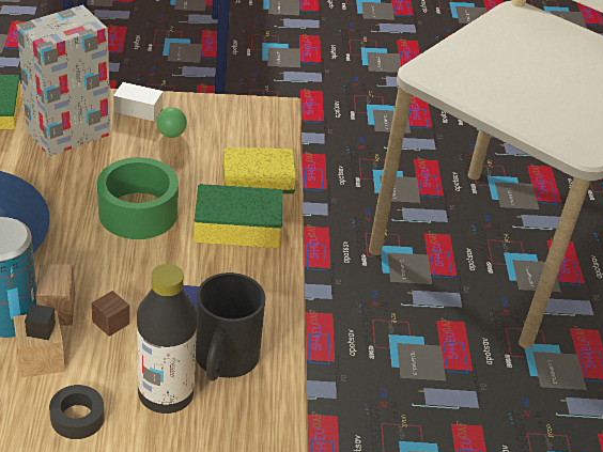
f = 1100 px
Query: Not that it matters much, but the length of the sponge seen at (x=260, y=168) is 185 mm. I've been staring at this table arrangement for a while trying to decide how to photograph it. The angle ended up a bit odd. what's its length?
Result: 185 mm
